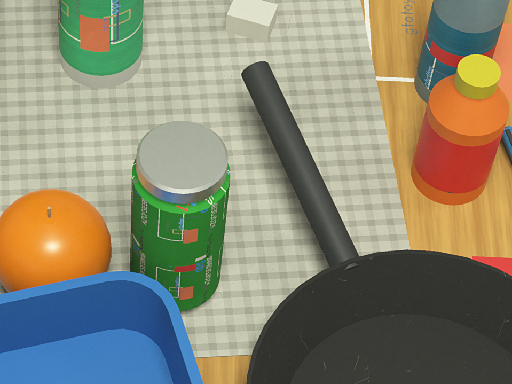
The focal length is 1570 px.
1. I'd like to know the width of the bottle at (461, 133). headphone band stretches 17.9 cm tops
5.6 cm or so.
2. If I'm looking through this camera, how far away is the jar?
About 100.2 cm.
